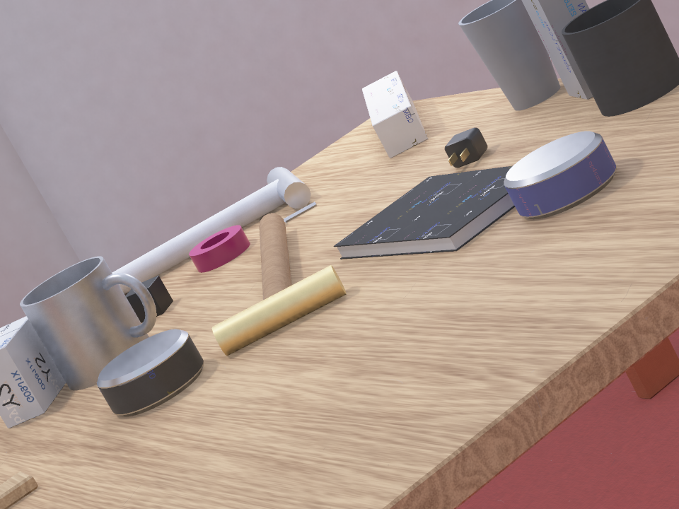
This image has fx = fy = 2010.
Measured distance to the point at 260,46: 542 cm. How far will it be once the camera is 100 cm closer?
Going by the figure you gave, it's 442 cm.
